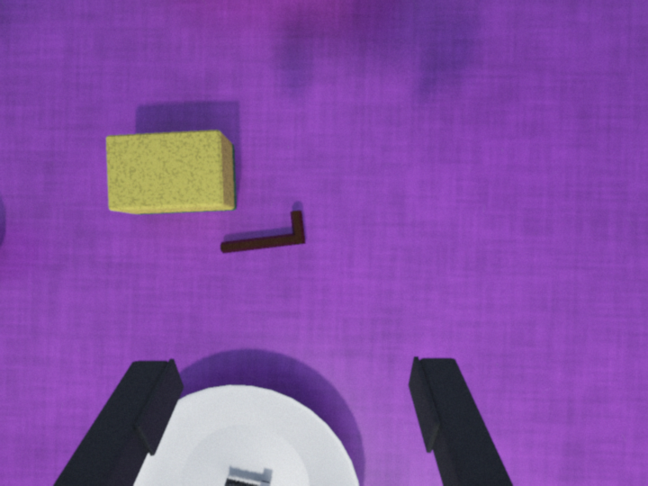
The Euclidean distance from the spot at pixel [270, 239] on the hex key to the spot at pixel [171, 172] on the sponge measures 8.8 centimetres.
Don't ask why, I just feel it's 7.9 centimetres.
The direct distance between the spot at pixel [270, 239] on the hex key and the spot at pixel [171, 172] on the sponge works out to 8.8 centimetres.
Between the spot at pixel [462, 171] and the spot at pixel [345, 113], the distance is 10.9 centimetres.
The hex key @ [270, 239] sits 25.3 centimetres from the camera.
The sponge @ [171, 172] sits 22.8 centimetres from the camera.
